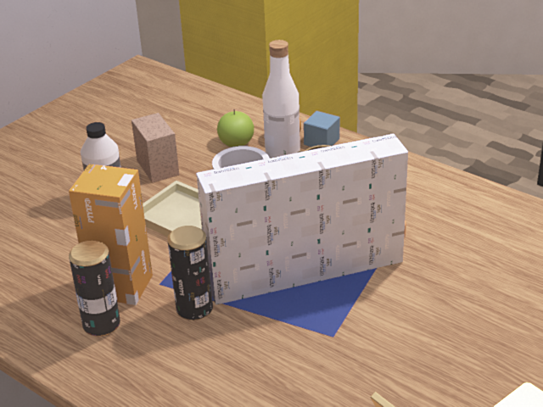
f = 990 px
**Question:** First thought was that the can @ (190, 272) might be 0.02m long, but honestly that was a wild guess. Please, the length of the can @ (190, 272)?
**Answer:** ~0.14m.

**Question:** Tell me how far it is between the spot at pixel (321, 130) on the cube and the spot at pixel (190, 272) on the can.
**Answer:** ~0.49m.

